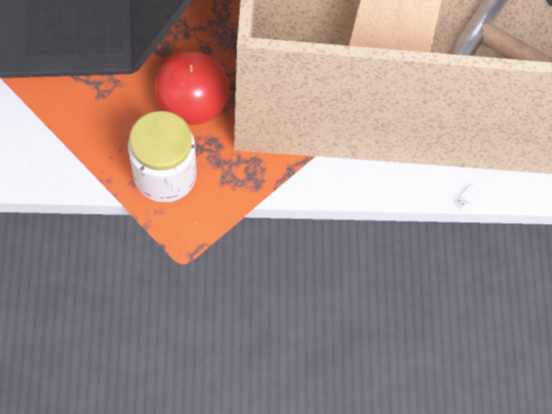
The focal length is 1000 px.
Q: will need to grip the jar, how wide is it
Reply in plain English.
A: Measured across, the jar comes to 67 millimeters.
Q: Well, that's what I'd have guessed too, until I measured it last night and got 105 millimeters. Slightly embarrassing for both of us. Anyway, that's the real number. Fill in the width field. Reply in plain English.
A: For the jar, the width is 105 millimeters.
